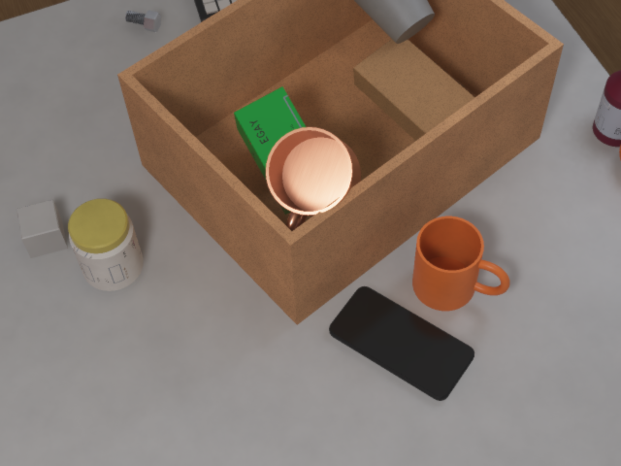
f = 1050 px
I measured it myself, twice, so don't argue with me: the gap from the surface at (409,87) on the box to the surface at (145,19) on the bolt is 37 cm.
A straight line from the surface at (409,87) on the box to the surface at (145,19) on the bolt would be 37 cm long.
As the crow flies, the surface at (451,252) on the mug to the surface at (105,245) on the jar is 37 cm.
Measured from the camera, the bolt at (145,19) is 131 cm away.
